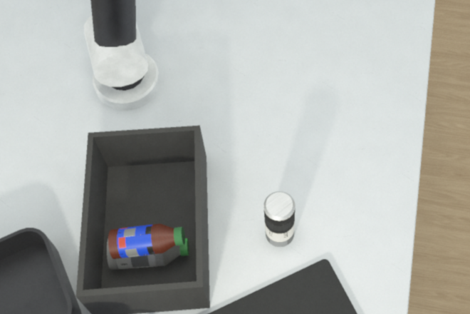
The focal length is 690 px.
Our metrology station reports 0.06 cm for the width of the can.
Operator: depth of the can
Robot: Roughly 114.5 cm from the viewpoint.
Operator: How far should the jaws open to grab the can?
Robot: I think there's been a mix-up: it looks like 5 cm, not 0.06 cm.
